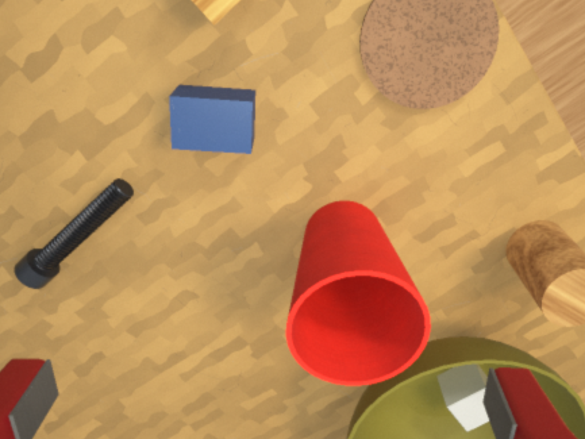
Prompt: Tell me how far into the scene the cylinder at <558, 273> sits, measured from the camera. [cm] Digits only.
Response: 32.3

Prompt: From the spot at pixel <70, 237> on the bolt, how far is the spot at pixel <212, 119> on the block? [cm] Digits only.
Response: 13.4

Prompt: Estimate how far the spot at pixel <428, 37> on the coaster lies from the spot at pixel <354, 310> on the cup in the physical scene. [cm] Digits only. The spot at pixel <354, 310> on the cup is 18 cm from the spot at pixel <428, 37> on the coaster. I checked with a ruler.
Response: 18

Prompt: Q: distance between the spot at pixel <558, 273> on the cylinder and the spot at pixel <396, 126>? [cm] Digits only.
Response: 13.8

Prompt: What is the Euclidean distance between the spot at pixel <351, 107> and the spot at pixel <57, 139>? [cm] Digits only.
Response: 19.2

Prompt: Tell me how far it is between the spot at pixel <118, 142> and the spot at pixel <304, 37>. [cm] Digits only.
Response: 13.9

